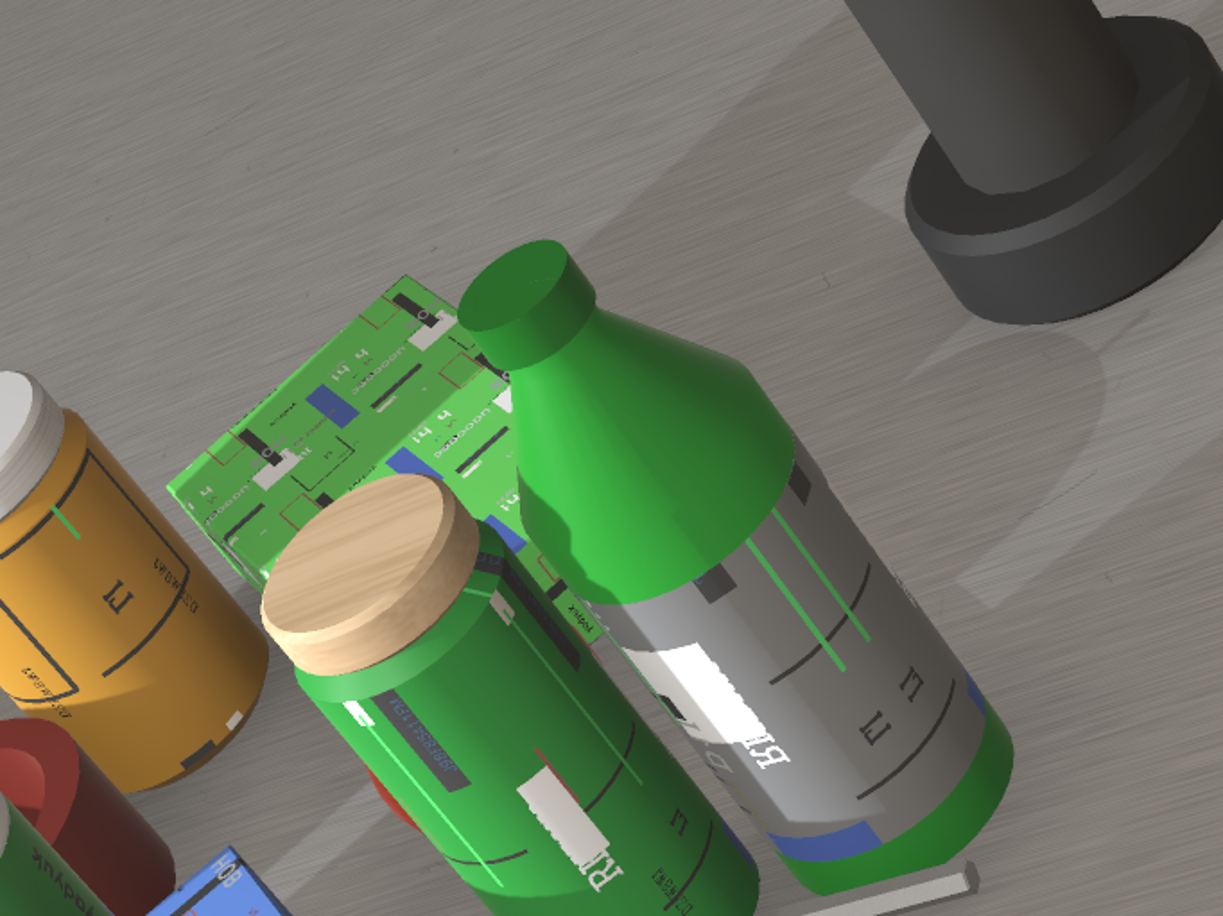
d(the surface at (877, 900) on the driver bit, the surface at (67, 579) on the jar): 30 centimeters
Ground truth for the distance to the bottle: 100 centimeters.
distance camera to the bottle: 100 centimeters
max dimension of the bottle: 18 centimeters
